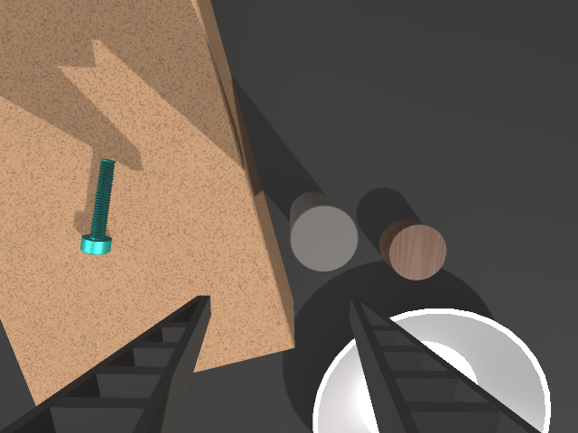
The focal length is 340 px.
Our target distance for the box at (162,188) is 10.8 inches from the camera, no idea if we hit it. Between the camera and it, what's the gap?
5.8 inches
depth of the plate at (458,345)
8.4 inches
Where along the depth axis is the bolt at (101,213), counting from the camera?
5.6 inches
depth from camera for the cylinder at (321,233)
5.3 inches
